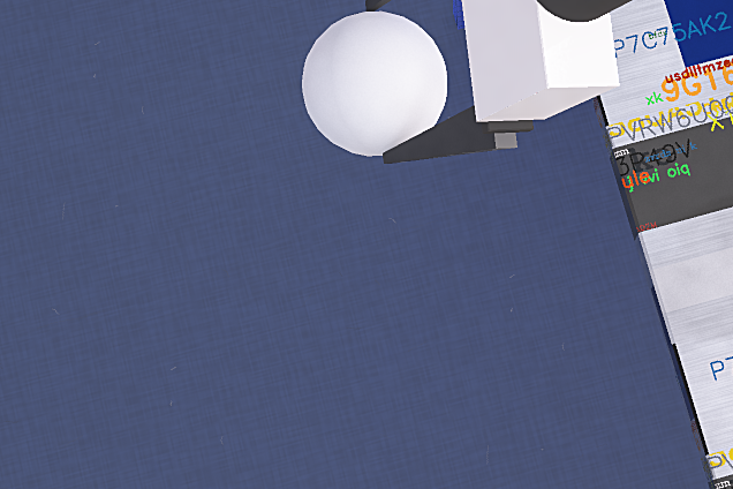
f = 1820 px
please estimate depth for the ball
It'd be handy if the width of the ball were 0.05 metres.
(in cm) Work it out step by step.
True span ≈ 6.6 cm
Edges: (310, 116), (436, 44)
Span in pixels = √((436 − 310)² + (116 − 44)²) = 145 px
Depth = focal length × true span / span in pixels = 1820 × 6.6 / 145 = 82.8 cm
